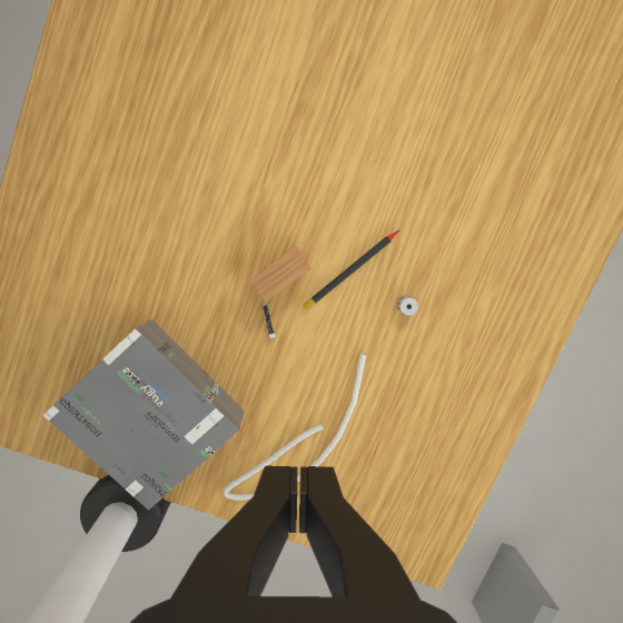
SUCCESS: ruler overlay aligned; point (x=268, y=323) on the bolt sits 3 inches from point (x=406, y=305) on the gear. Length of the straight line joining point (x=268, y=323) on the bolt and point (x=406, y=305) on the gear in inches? 3 inches
